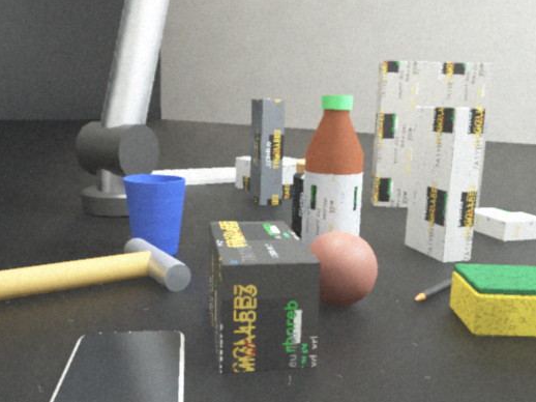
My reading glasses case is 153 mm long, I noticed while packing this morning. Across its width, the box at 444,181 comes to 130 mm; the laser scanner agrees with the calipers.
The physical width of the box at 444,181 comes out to 130 mm.
